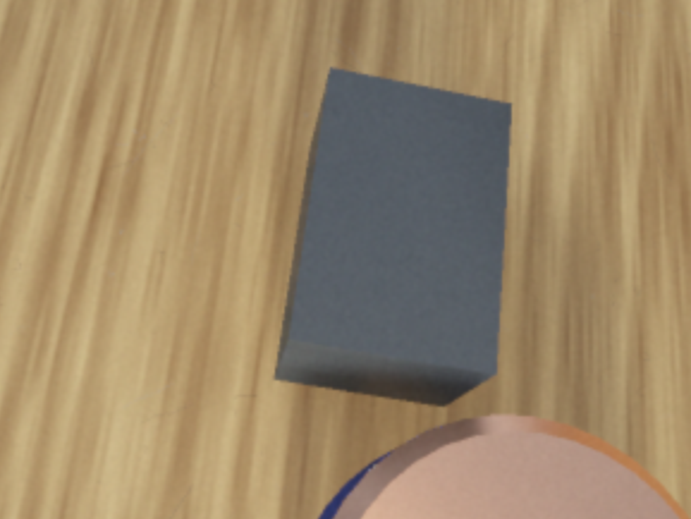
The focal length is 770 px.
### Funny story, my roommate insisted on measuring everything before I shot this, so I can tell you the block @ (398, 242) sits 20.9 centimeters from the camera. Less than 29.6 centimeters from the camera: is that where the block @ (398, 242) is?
Yes

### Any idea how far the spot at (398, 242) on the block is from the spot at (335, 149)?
3.2 centimeters

